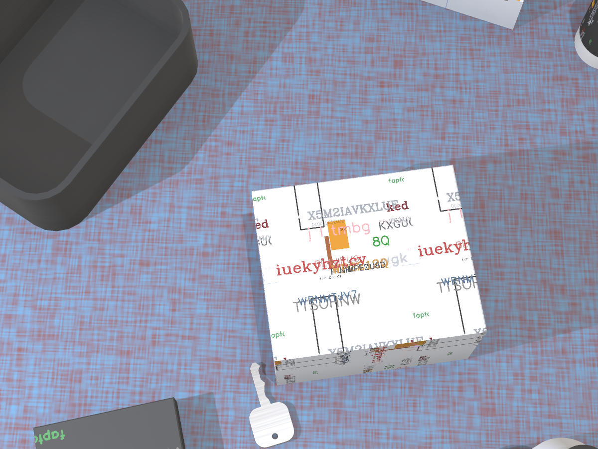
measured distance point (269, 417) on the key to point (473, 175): 223mm
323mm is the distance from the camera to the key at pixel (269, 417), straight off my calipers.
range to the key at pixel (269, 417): 323mm
